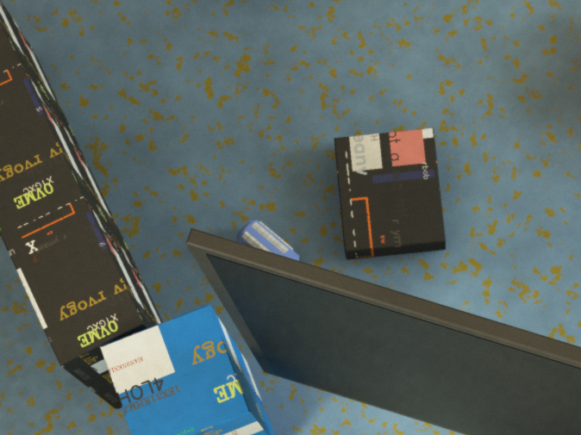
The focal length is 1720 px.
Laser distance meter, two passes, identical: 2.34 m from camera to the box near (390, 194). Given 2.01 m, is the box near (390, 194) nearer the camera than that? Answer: No
